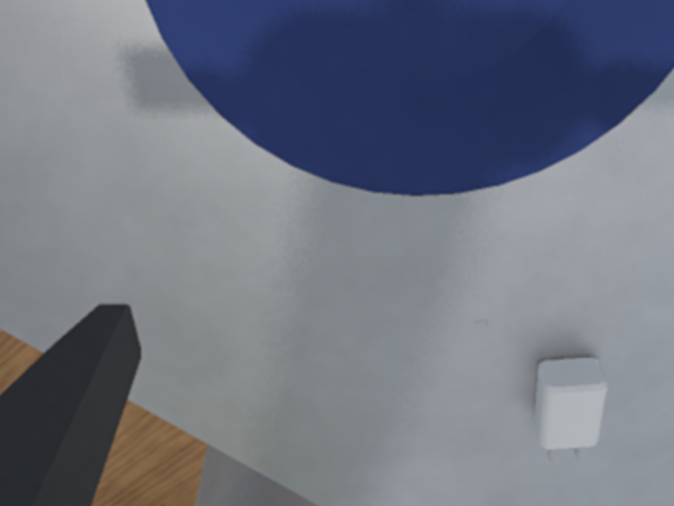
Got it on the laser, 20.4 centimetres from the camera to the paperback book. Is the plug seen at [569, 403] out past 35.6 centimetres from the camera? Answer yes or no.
no
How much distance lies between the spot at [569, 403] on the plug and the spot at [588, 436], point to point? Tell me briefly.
Roughly 2.6 centimetres.
